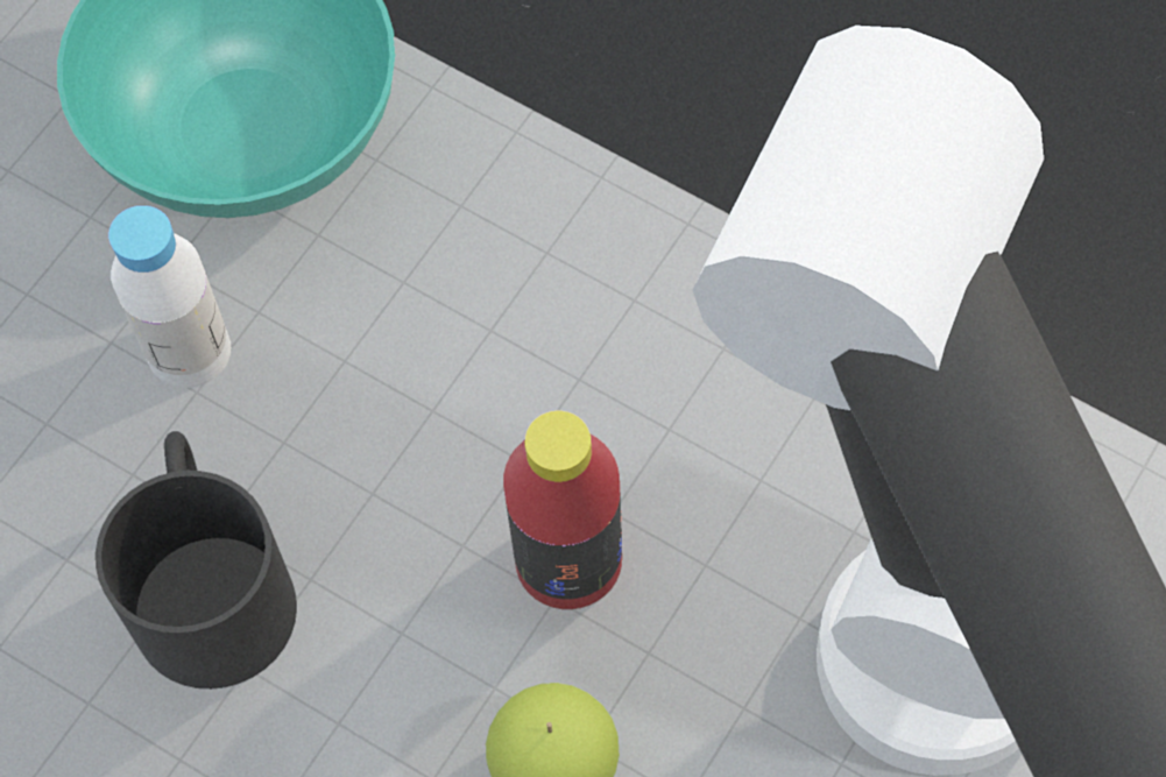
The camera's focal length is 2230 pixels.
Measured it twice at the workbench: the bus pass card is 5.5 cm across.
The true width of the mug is 11 cm.
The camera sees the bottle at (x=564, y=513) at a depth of 104 cm.
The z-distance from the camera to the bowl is 126 cm.
